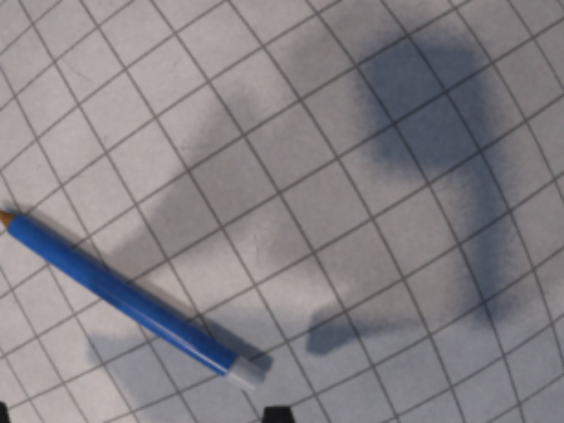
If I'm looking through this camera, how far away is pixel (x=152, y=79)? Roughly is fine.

13 cm

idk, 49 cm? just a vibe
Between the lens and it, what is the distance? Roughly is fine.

13 cm

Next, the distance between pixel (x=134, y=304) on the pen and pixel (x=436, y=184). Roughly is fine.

10 cm

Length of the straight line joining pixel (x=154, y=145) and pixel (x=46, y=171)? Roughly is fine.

4 cm

